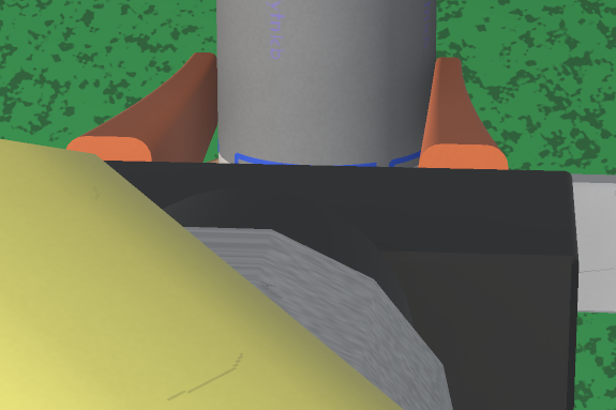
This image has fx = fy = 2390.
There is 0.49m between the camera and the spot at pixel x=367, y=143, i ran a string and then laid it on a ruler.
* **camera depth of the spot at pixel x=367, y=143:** 0.49m
